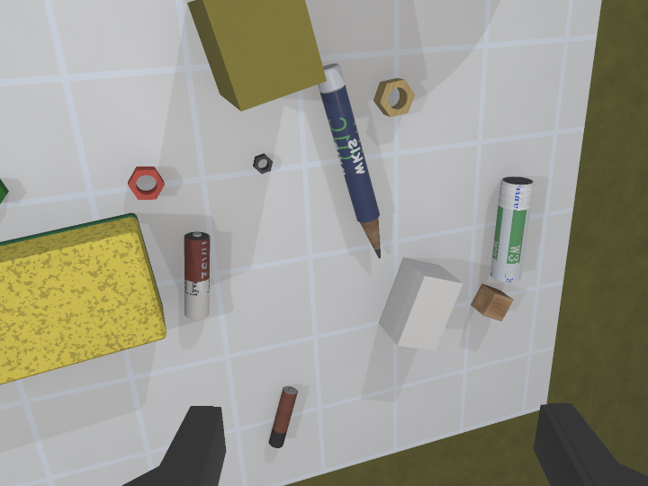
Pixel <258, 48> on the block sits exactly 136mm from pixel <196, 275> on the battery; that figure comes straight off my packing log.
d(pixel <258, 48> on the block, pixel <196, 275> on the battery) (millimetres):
136
